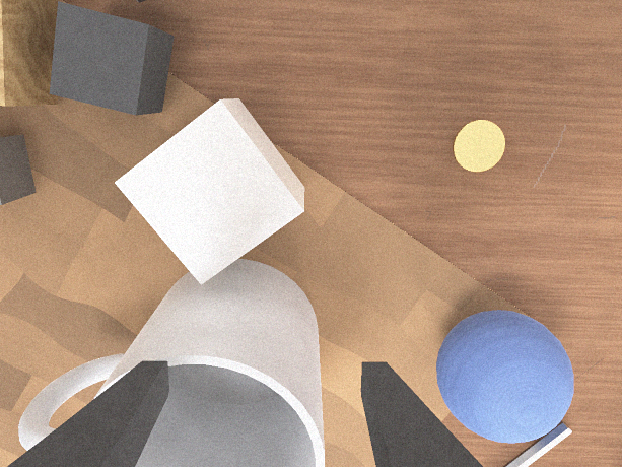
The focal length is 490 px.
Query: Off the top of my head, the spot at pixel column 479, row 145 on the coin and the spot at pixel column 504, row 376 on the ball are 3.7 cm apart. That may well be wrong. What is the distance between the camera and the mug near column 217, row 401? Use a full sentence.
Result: The distance from the camera to the mug near column 217, row 401 is 24.8 cm.
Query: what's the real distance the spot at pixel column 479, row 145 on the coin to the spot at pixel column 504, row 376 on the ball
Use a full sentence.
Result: The spot at pixel column 479, row 145 on the coin and the spot at pixel column 504, row 376 on the ball are 9.9 cm apart.
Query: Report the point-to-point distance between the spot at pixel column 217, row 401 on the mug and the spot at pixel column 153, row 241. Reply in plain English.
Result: Straight-line distance, the spot at pixel column 217, row 401 on the mug to the spot at pixel column 153, row 241: 8.8 cm.
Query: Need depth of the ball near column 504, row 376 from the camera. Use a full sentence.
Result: Relative to the camera, the ball near column 504, row 376 sits at a depth of 19.2 cm.
